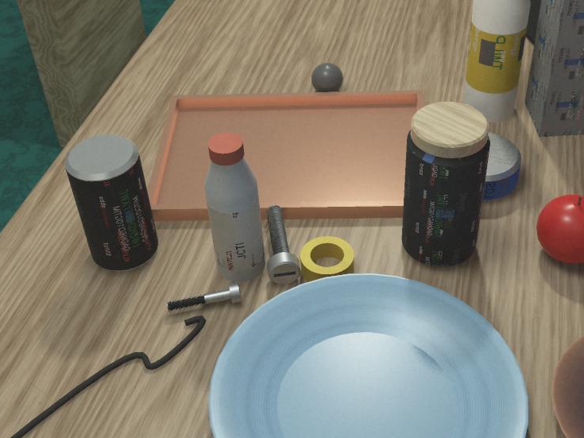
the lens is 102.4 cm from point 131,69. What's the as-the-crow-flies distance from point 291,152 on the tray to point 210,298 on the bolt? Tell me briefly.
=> I get 22.6 cm.
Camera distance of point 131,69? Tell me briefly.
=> It's 102.4 cm away.
